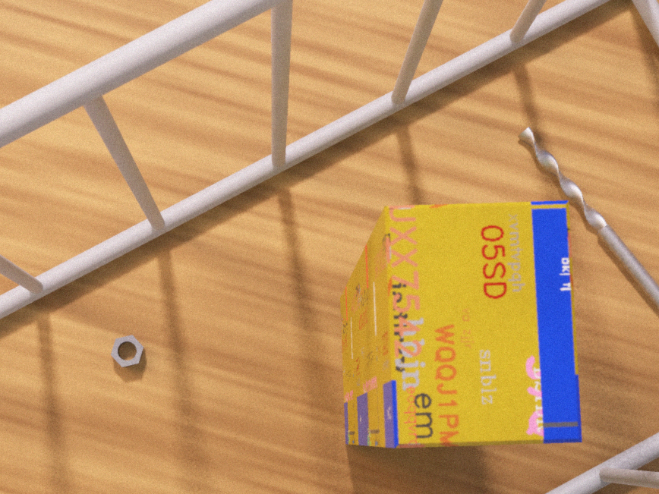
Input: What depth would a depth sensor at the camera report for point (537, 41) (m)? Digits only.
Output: 0.51
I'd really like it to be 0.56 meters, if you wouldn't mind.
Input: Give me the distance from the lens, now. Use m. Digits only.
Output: 0.51
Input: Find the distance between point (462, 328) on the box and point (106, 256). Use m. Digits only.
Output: 0.22
